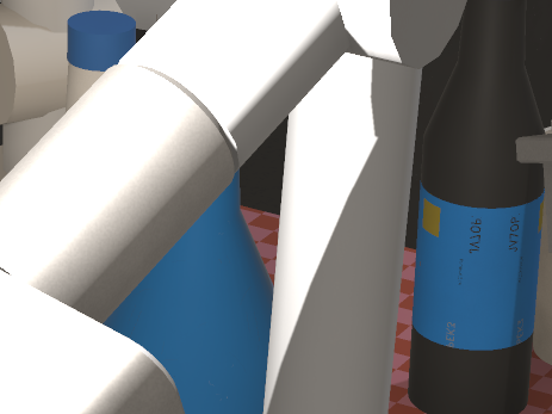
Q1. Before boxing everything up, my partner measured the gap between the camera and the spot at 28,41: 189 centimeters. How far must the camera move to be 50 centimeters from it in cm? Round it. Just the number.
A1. 139

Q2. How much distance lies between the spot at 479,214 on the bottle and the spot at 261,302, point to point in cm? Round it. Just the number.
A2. 36

